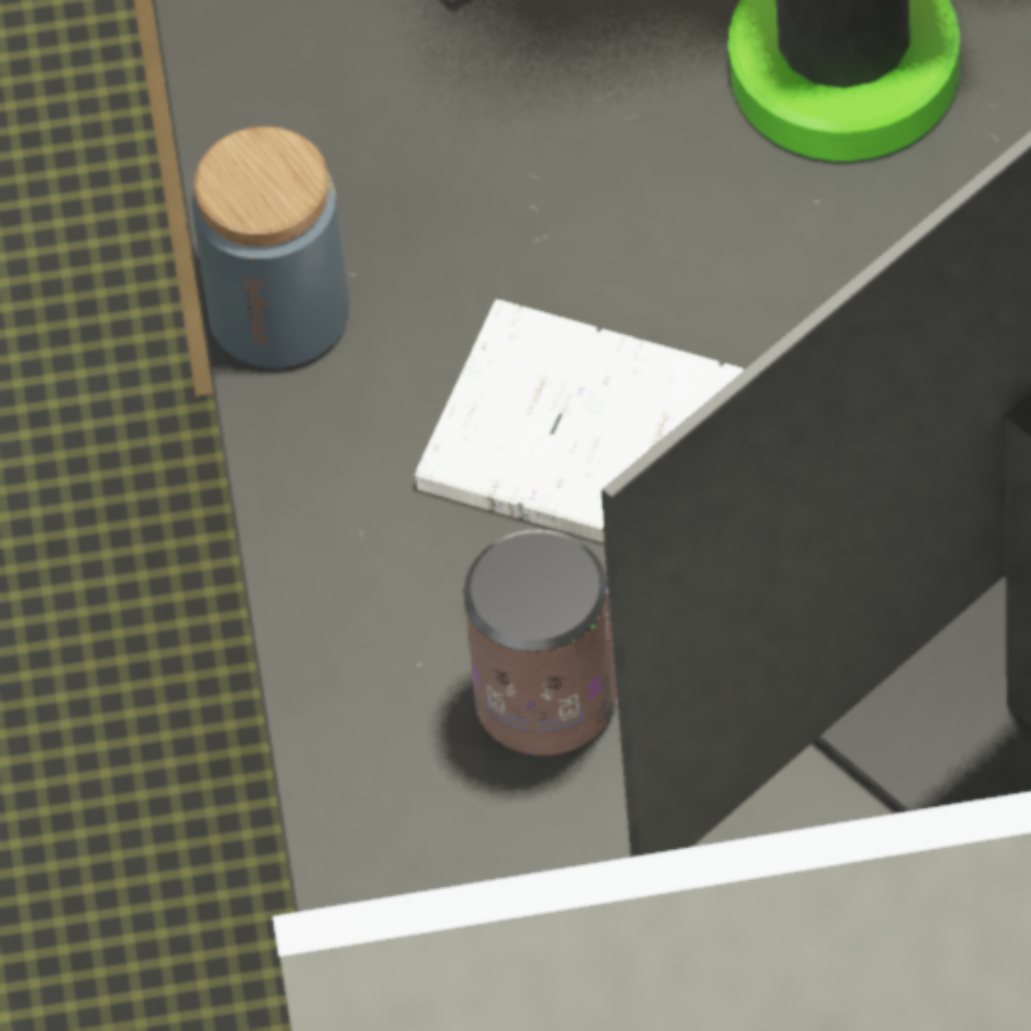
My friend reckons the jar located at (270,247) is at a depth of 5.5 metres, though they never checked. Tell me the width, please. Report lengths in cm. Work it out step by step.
Distance ≈ 419.0 cm
Edges: (201, 257), (340, 237)
Size in the image = √((340 - 201)² + (257 - 237)²) = 140 px
Focal length ≈ 7890 px
Actual size = distance · size in the image / focal length = 419.0 · 140 / 7890 = 7.4 cm
